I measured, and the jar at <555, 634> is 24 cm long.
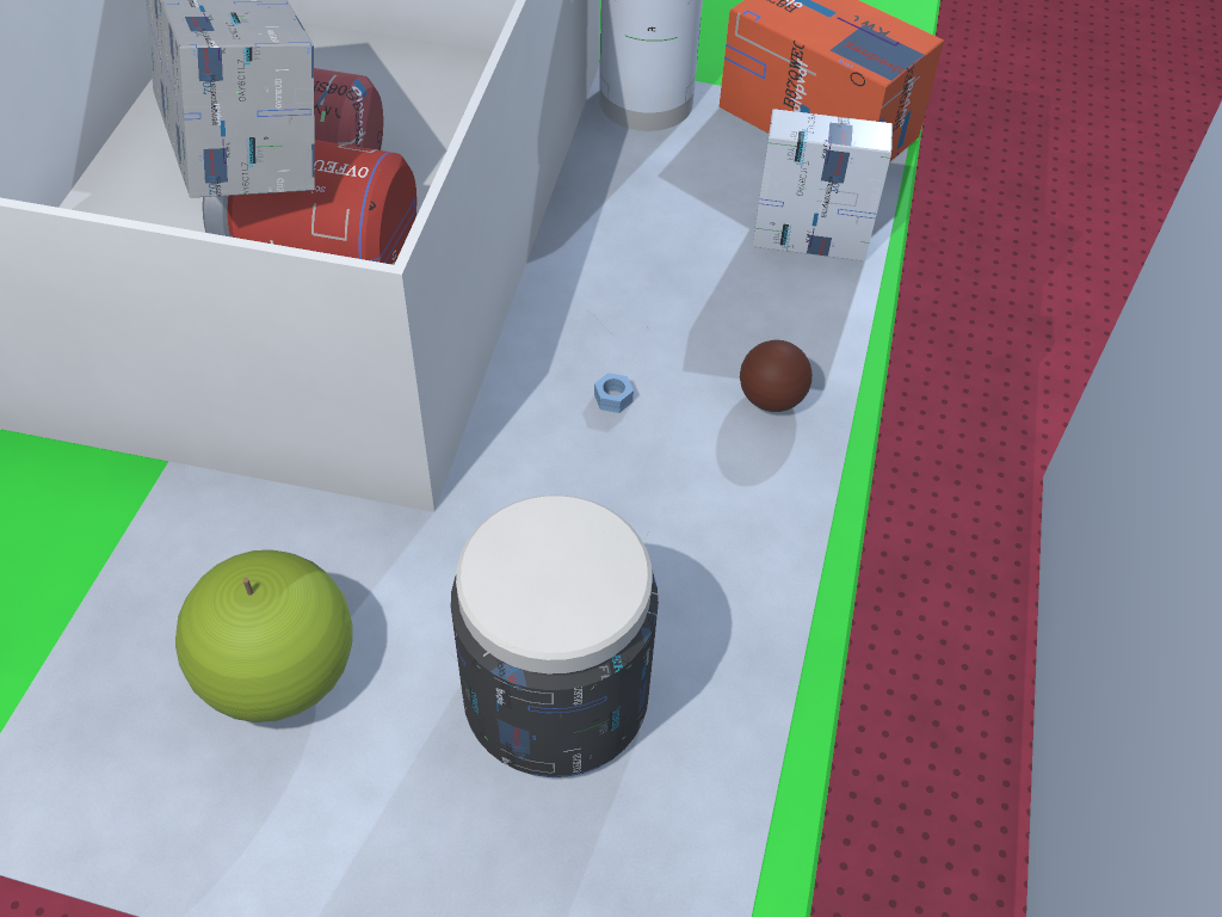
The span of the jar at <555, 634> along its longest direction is 24 cm.
